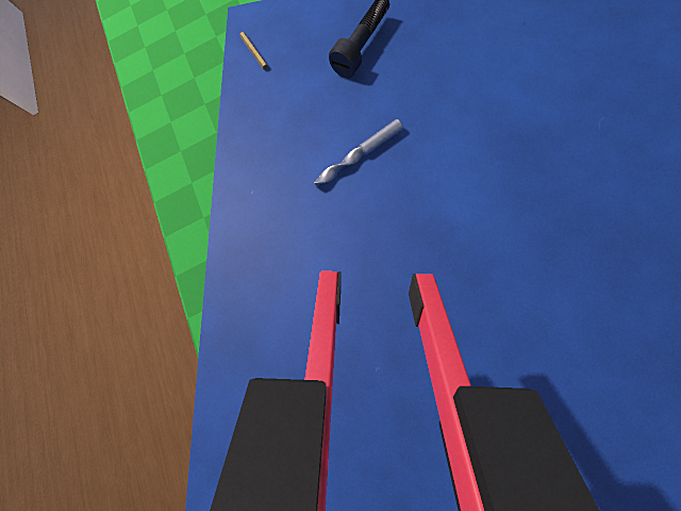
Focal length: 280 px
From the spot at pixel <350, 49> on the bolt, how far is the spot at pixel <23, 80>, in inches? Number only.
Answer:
90.3
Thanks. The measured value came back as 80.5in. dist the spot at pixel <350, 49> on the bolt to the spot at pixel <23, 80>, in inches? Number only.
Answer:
80.5
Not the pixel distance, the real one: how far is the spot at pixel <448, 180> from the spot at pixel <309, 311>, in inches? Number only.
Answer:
4.4
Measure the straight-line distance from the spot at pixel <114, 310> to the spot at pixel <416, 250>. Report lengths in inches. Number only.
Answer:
48.2
